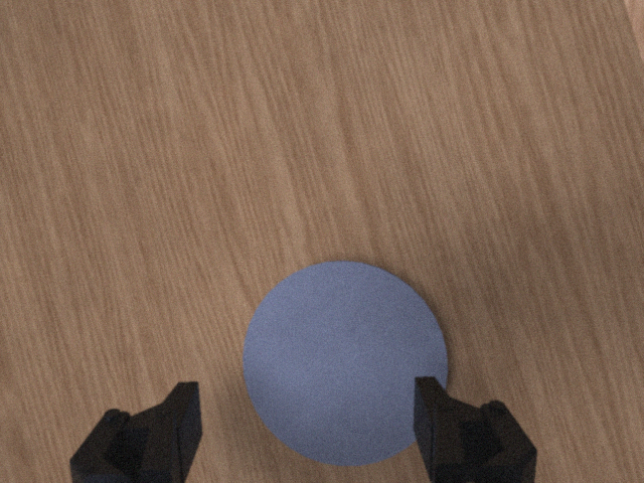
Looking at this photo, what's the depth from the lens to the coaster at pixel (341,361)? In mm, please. 258 mm.
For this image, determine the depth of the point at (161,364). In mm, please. 276 mm.
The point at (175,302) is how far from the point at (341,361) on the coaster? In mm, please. 92 mm.
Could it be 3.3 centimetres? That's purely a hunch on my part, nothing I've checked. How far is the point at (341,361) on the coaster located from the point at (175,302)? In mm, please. 92 mm.
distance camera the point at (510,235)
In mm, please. 249 mm.
